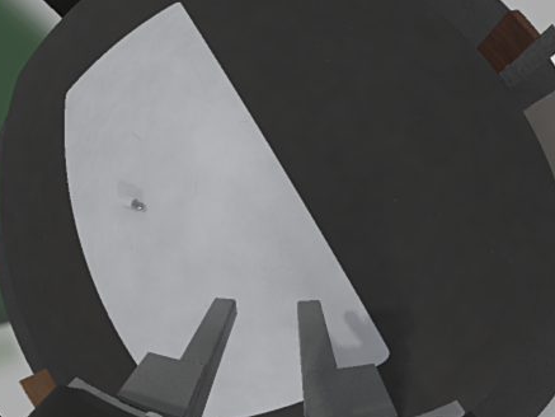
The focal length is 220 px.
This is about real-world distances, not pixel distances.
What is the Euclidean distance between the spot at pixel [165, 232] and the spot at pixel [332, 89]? approx 24.6 centimetres
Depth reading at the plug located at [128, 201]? Somewhere near 22.6 centimetres.
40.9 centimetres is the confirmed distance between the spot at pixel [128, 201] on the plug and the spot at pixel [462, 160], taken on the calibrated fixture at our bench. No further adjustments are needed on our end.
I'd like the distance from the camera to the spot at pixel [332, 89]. 22.9 centimetres.
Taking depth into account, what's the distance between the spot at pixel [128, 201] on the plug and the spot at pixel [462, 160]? 40.9 centimetres
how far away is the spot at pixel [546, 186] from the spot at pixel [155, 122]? I get 62.8 centimetres.
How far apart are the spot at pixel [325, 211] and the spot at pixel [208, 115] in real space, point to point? 17.3 centimetres
